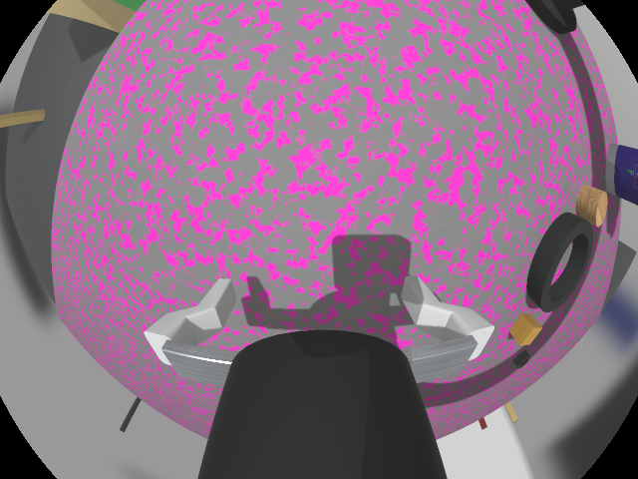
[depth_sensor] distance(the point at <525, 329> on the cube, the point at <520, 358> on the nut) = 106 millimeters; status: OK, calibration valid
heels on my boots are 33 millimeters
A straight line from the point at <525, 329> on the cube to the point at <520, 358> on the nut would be 106 millimeters long.
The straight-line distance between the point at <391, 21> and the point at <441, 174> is 101 millimeters.
